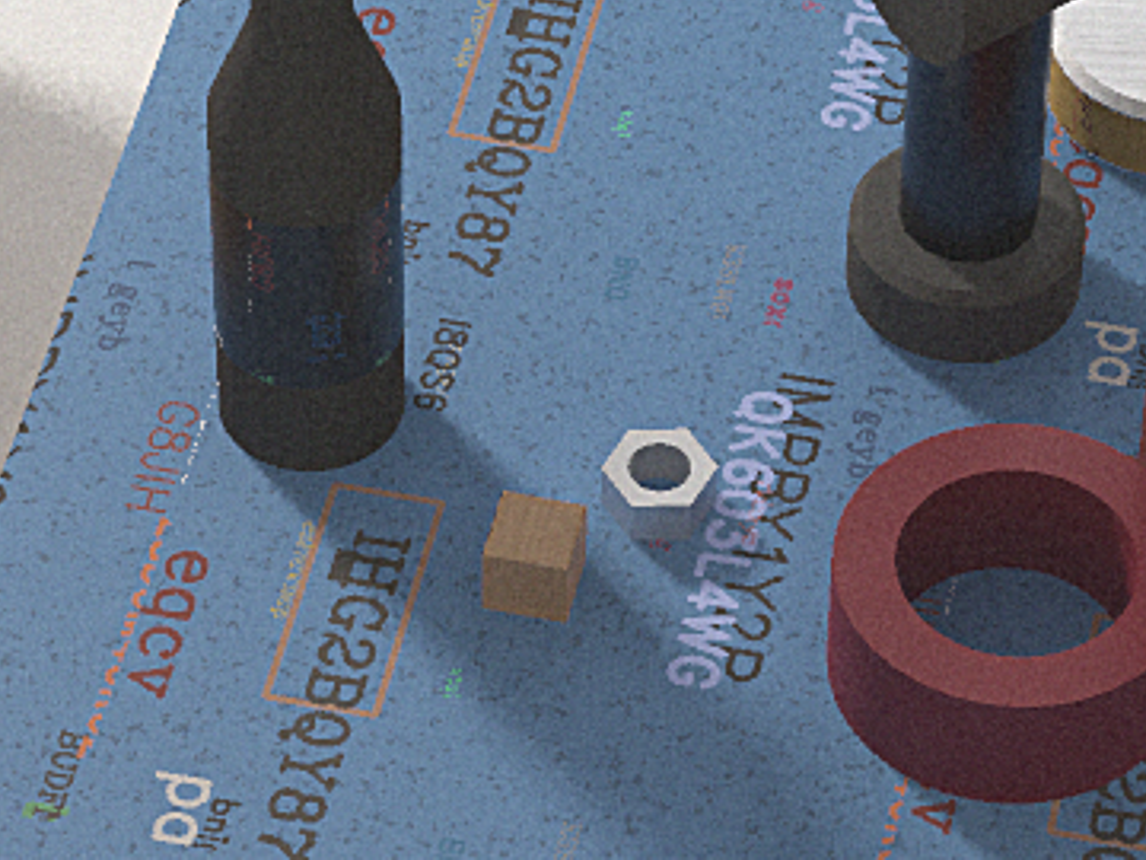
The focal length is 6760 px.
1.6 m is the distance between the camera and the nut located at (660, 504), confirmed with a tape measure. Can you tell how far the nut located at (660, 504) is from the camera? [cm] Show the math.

Distance from the camera ≈ 160.0 cm (from the question)
No estimate is needed, so the answer is 160.0 cm.
